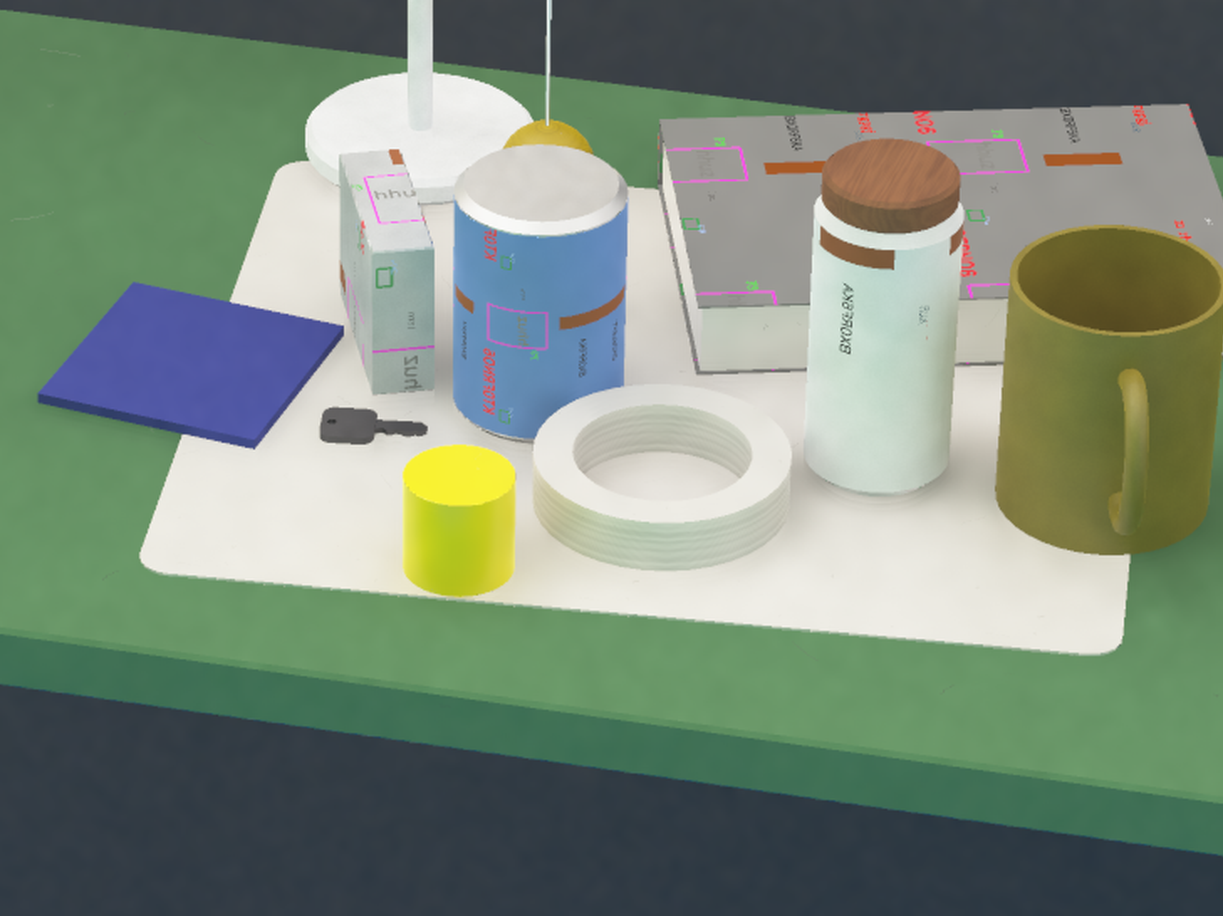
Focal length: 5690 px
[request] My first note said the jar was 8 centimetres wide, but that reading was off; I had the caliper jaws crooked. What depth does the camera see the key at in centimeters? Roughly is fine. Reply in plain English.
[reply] Approximately 244 centimetres.
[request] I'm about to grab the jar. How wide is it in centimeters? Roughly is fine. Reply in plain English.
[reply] About 6 centimetres across.
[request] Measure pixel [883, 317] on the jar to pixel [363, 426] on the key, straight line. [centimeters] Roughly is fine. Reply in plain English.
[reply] Close to 24 centimetres.
